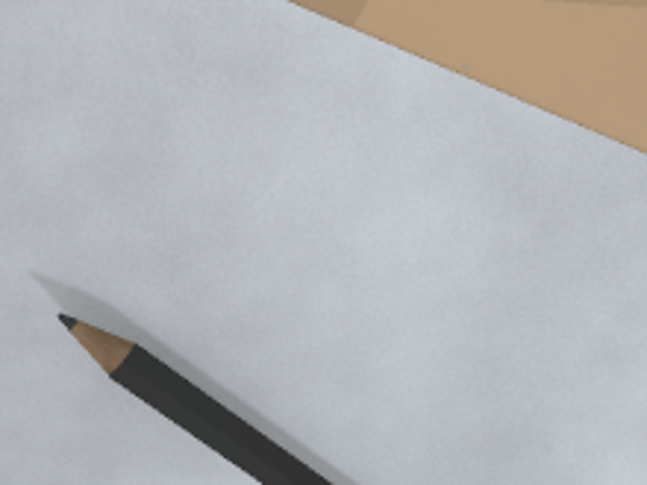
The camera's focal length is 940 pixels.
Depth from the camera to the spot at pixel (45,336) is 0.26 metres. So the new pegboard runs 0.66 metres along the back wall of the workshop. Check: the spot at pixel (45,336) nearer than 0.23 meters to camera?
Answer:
No
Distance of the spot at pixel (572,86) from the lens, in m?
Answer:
0.217 meters
